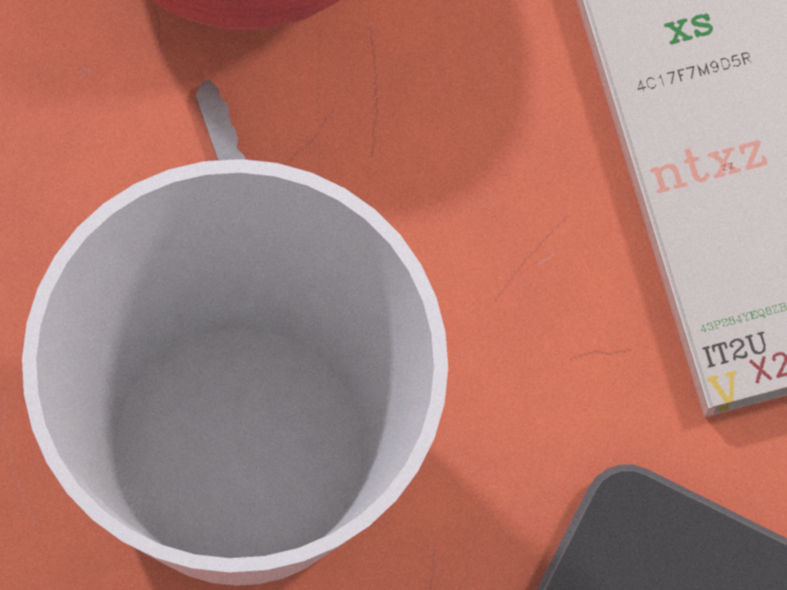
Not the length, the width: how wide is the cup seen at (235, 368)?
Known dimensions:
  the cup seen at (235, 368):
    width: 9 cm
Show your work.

Actual size ~ 9.0 cm (as stated)
No estimate is needed, so the answer is 9.0 cm.
